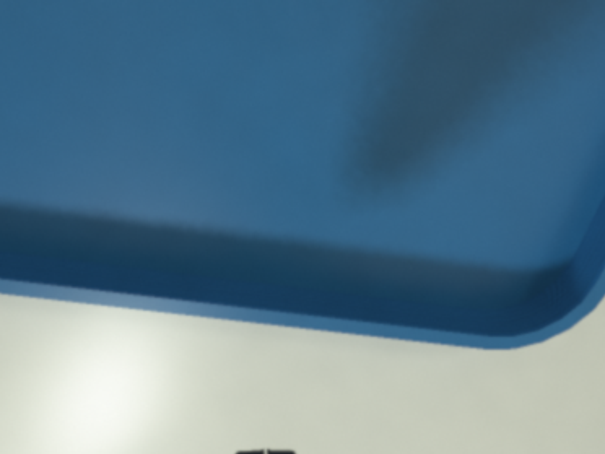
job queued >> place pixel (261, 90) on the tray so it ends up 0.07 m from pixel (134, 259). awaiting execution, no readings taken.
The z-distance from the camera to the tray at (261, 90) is 0.142 m.
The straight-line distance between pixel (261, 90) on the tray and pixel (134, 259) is 0.068 m.
